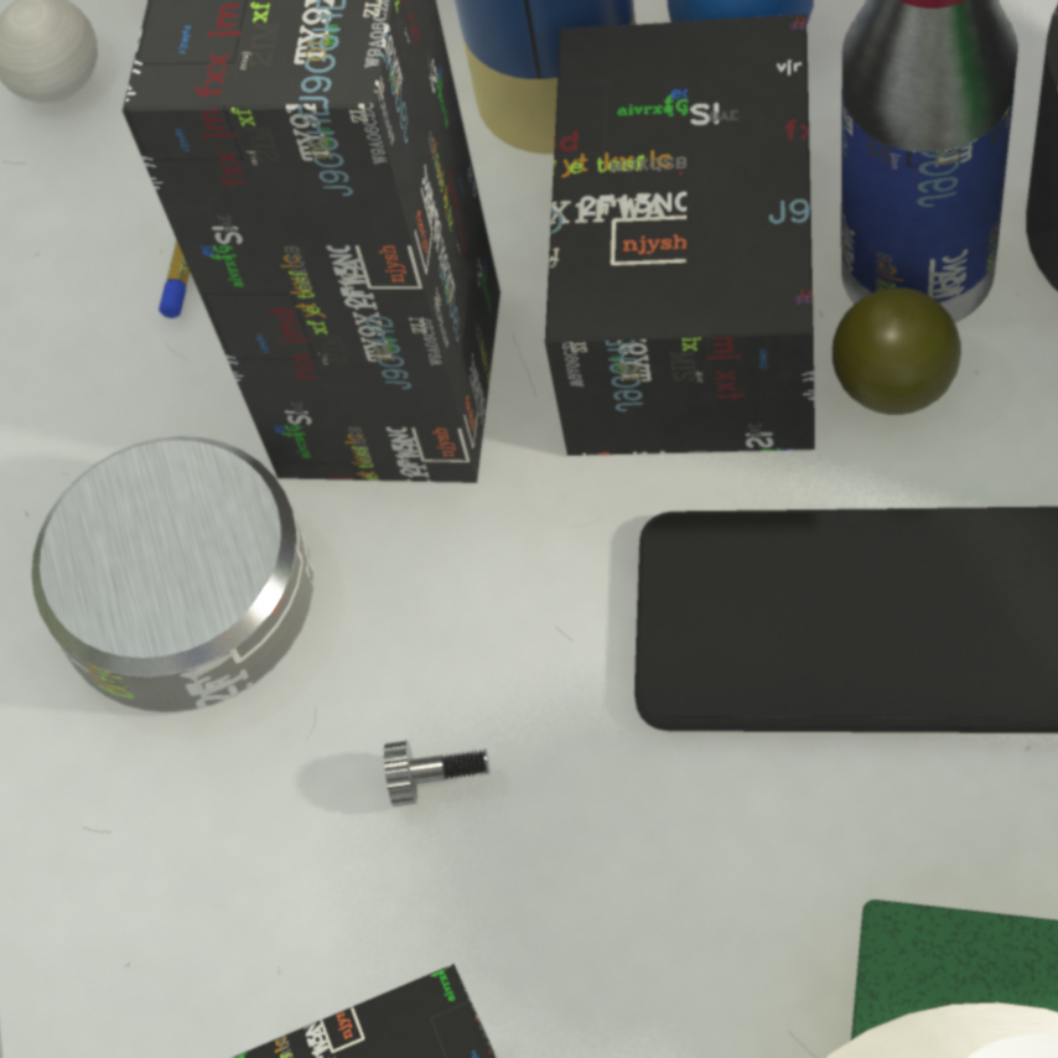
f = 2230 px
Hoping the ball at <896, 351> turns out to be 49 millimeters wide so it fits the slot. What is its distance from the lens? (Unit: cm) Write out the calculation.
Real size ≈ 3.9 cm
Endpoints: (833, 351), (960, 351)
Size in pixels = 960 - 833 = 127 px
Distance from the camera = focal length * real size / size in pixels = 2230 * 3.9 / 127 = 68.5 cm
